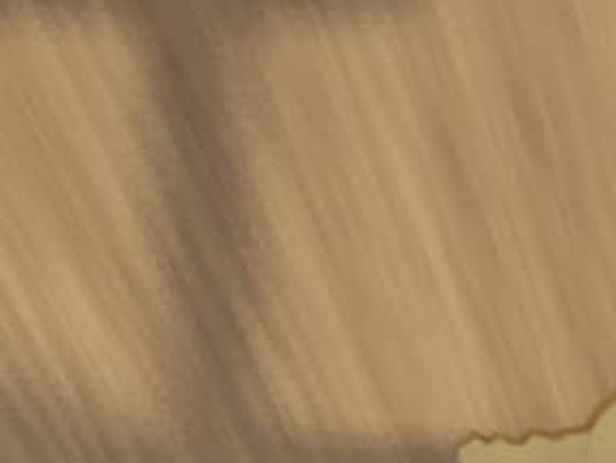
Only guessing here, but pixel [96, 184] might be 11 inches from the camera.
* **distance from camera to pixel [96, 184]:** 7.1 inches
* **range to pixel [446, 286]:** 7.4 inches
